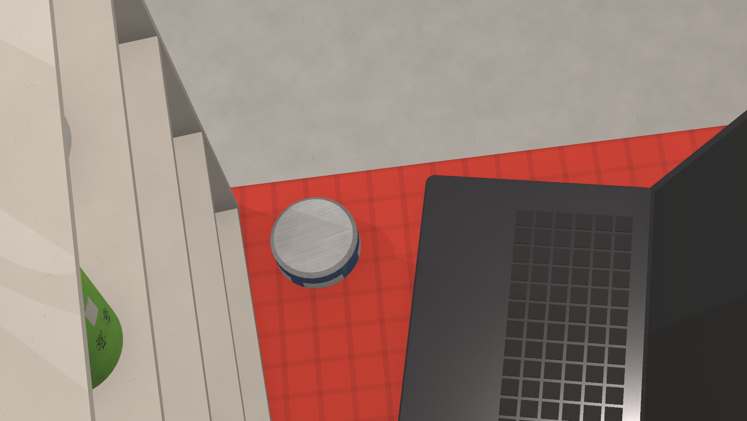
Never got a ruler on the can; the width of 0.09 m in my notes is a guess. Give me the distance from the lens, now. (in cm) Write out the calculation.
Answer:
True size ≈ 8.3 cm
Edges: (276, 260), (355, 225)
Apparent size = √((355 − 276)² + (260 − 225)²) = 86 px
Focal length ≈ 1480 px
Distance = focal length × true size / apparent size = 1480 × 8.3 / 86 = 142.8 cm
